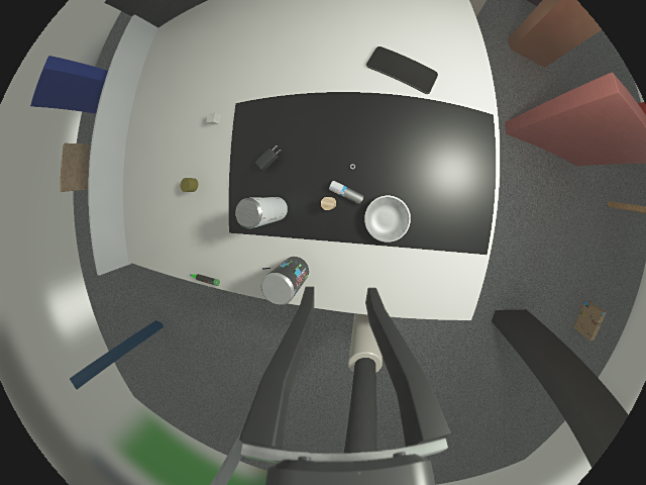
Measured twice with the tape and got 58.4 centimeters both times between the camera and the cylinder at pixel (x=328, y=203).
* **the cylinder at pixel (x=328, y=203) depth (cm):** 58.4
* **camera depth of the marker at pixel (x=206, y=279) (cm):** 75.7
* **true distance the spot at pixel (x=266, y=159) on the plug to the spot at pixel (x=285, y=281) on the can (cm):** 36.1
